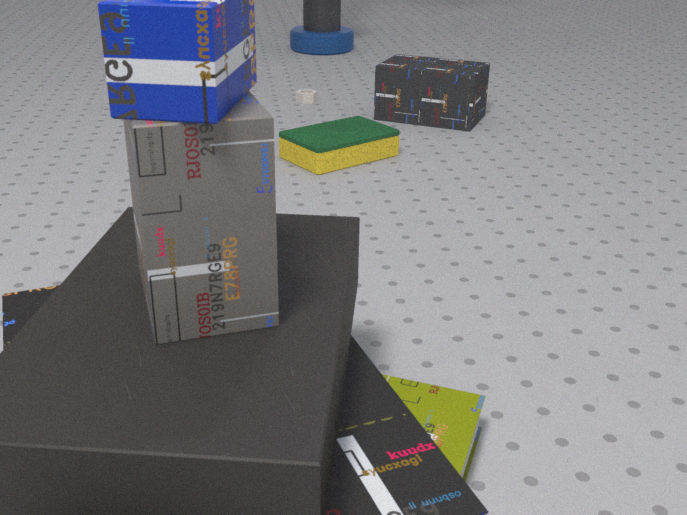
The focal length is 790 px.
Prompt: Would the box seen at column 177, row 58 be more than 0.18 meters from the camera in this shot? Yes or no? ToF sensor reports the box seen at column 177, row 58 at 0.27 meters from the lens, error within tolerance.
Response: Yes.

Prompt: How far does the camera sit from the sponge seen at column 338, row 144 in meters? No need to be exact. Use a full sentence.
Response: The sponge seen at column 338, row 144 is at a depth of 0.79 meters.

